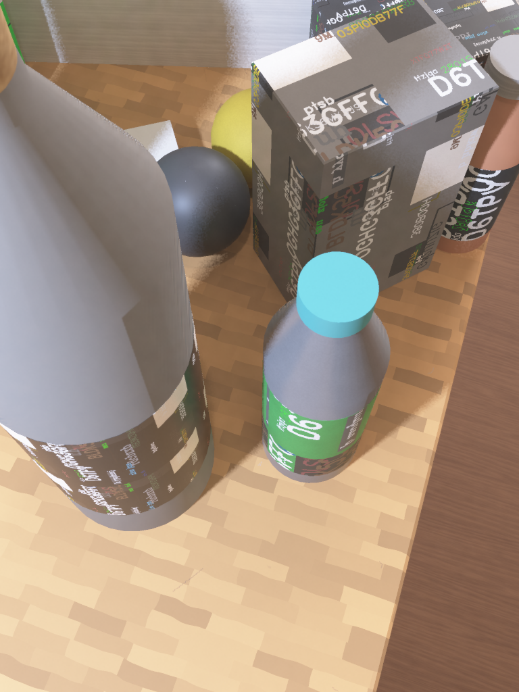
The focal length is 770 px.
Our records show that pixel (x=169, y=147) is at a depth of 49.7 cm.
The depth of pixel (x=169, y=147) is 49.7 cm.
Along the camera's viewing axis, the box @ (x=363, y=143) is 33.3 cm out.
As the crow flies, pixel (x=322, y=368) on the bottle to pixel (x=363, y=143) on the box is 10.1 cm.
